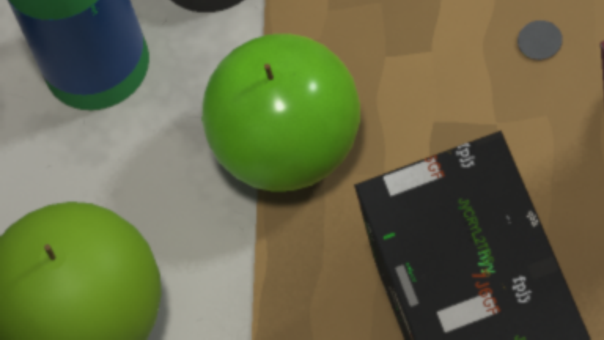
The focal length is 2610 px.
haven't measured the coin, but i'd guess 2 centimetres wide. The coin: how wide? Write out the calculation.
Depth ≈ 114.1 cm
Edge pixels: (518, 40), (562, 40)
Size in the image = 562 − 518 = 44 px
True size = depth × size in the image / focal length = 114.1 × 44 / 2610 = 1.9 cm
